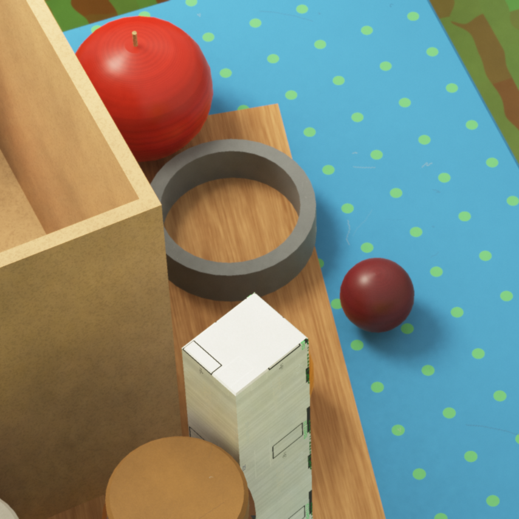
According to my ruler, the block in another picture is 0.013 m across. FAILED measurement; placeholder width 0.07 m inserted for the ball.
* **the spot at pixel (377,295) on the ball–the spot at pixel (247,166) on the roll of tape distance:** 0.13 m.
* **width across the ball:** 0.04 m.
